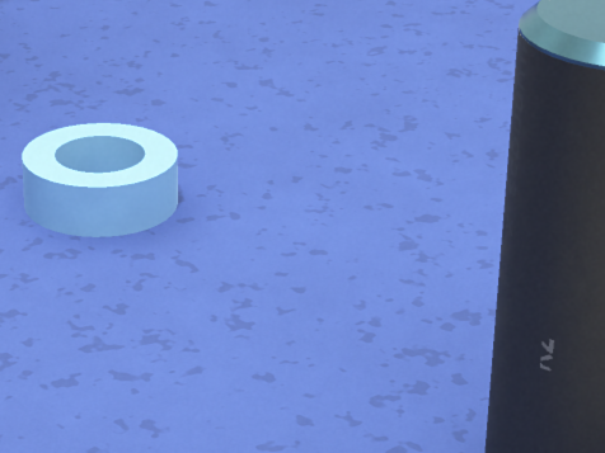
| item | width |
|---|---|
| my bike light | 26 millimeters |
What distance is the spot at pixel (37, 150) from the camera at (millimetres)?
644 millimeters
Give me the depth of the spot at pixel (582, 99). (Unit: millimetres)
430 millimeters
